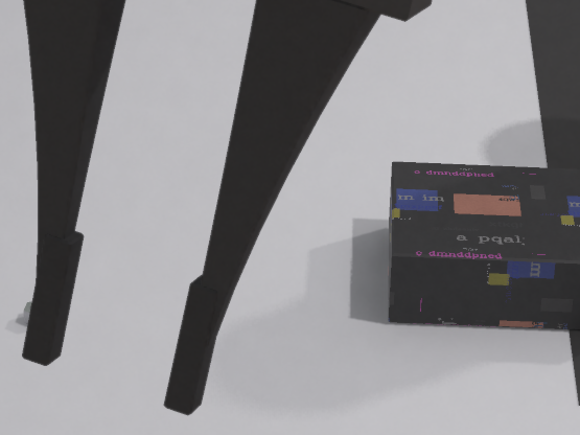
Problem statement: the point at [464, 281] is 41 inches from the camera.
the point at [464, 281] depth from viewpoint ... 41 inches
